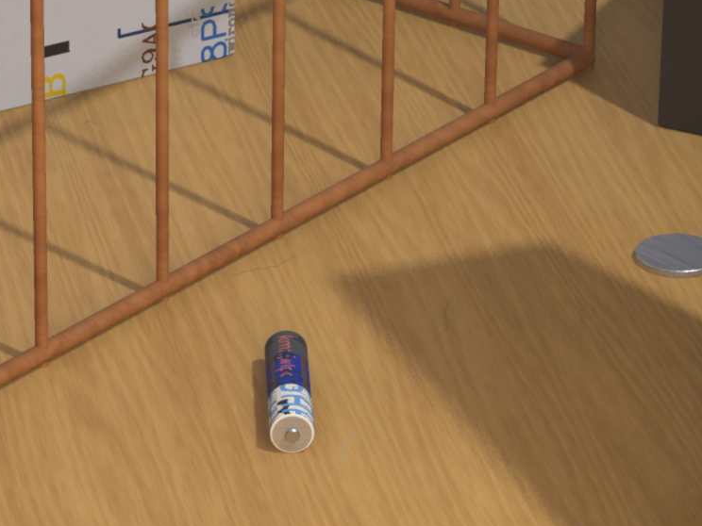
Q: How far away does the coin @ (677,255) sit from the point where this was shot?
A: approx. 1302 mm
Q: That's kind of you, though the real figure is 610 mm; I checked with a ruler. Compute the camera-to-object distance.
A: 610 mm
